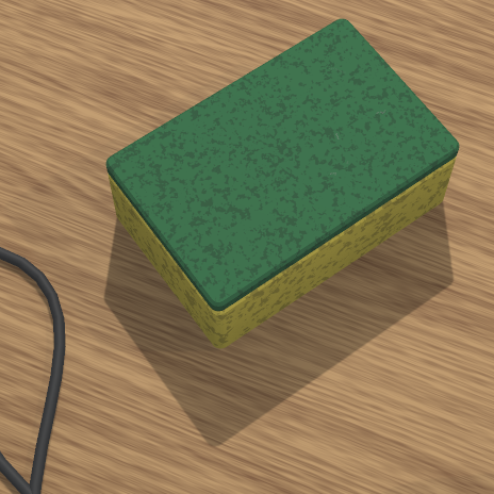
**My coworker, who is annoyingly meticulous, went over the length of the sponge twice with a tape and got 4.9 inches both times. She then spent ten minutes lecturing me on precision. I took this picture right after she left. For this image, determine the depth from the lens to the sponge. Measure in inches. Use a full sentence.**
The distance from the camera to the sponge is 19 inches.

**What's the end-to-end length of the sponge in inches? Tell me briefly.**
Along its longest axis, the sponge measures 4.9 inches.

